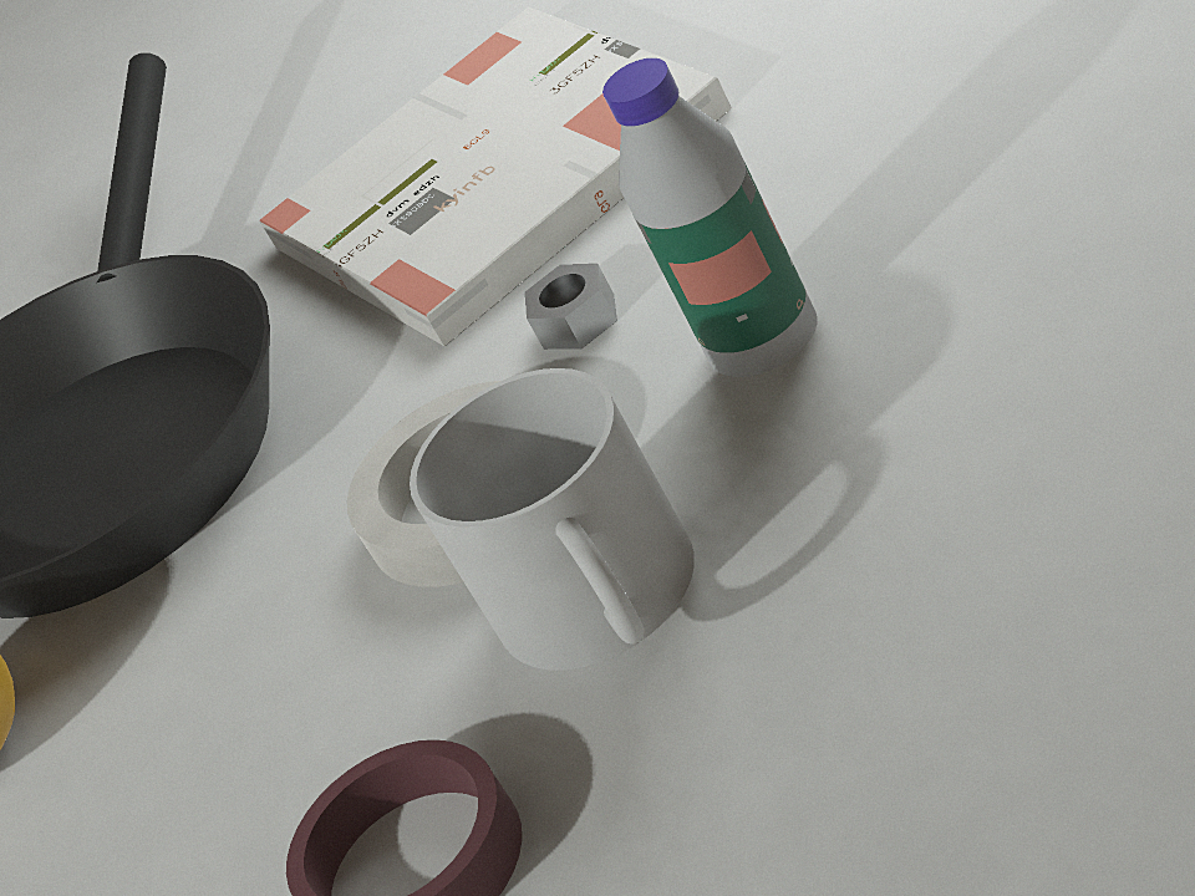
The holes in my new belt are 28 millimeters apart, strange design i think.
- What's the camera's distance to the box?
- Approx. 1395 millimeters.
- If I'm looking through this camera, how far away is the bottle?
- Approx. 1159 millimeters.
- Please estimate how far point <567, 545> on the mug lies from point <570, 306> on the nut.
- Approx. 241 millimeters.
